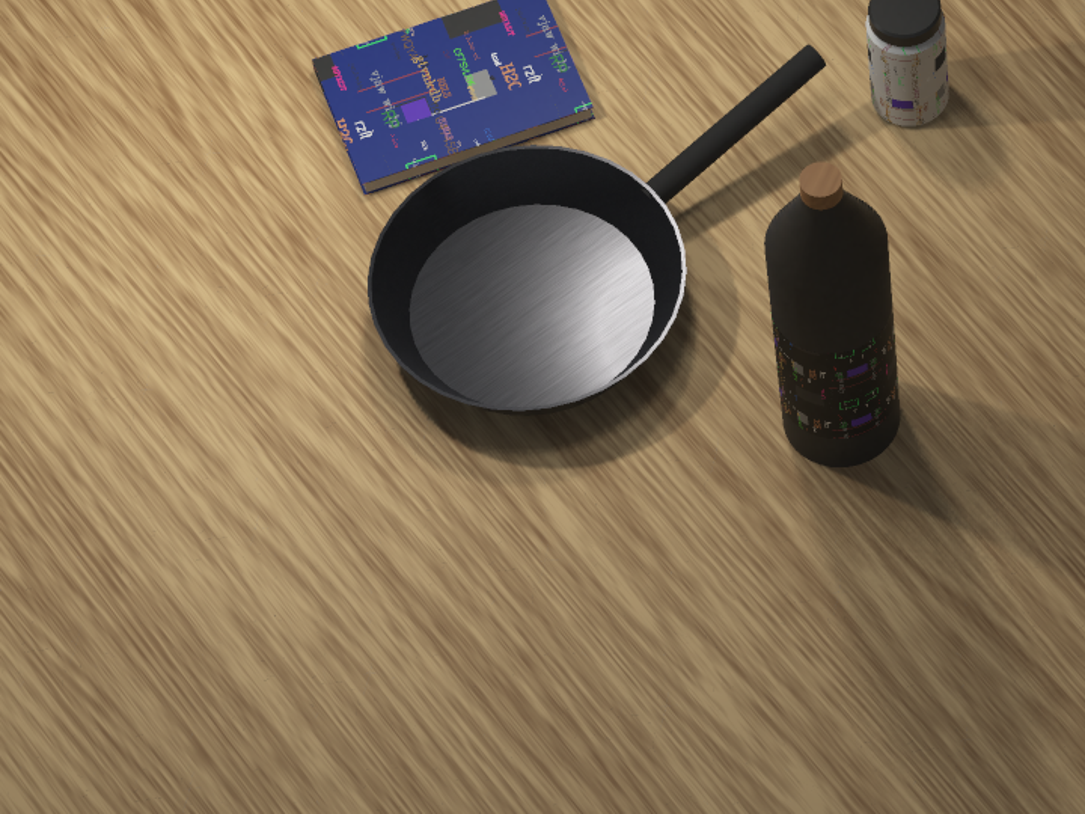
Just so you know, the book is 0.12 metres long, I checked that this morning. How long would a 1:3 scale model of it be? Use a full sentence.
It works out to 0.04 metres.

